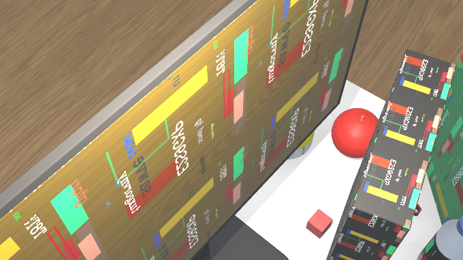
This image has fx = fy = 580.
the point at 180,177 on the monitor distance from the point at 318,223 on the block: 14.6 in
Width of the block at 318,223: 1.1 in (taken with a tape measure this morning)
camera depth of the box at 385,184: 21 in
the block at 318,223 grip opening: 1.1 in
